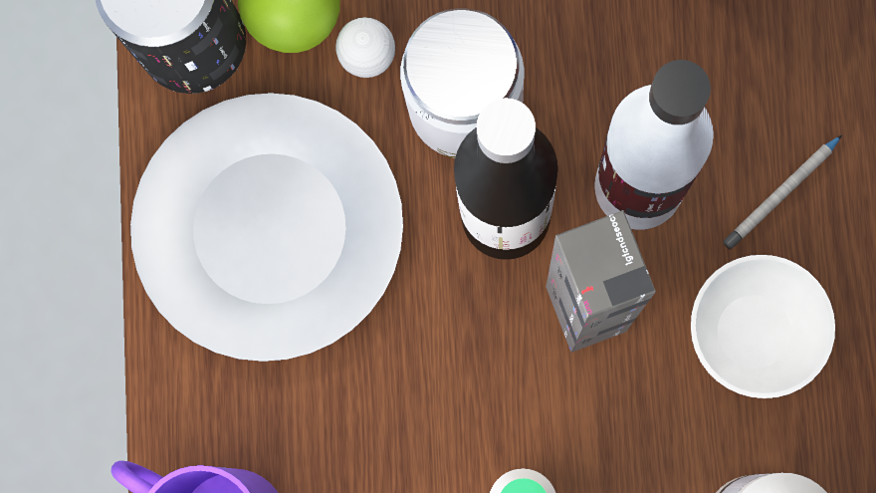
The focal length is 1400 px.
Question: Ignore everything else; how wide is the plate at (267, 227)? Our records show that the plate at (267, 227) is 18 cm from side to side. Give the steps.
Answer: True size ≈ 18.0 cm (from the question)
So the width is 18.0 cm.
